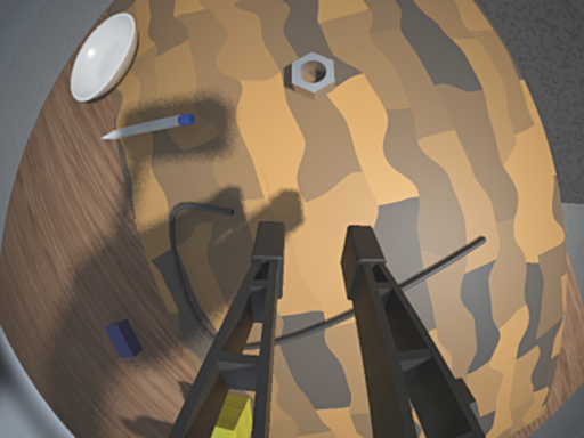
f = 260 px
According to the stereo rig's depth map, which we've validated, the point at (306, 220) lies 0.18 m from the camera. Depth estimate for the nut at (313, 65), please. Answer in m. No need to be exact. 0.16 m
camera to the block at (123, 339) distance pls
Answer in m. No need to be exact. 0.2 m
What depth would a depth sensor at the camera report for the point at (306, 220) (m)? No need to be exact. 0.18 m
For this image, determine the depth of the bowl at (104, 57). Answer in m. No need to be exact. 0.19 m
